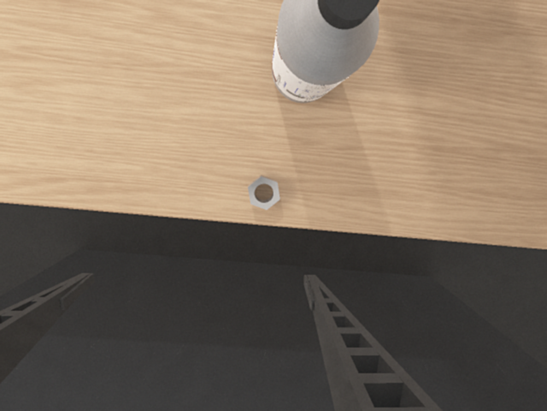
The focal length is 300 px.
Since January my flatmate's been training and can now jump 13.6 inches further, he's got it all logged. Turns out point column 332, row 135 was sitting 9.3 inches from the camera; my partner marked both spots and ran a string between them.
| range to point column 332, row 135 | 9.3 inches |
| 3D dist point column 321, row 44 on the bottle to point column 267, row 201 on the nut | 5 inches |
